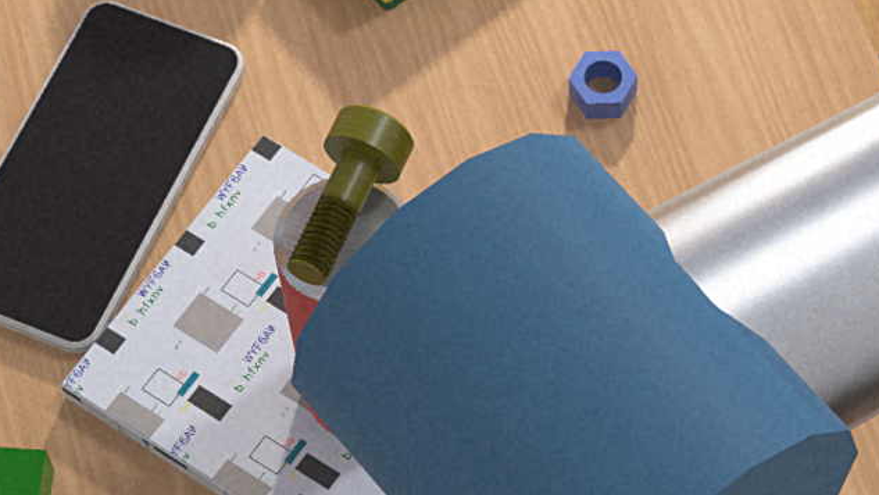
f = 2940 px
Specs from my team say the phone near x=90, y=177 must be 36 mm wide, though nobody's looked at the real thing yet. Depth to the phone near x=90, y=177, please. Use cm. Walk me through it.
Physical span ~ 7.7 cm
Edge pixels: (15, 134), (167, 216)
Span in pixels = sqrt((167 - 15)**2 + (216 - 134)**2) = 173 px
Depth = focal length * physical span / span in pixels = 2940 * 7.7 / 173 = 130.9 cm
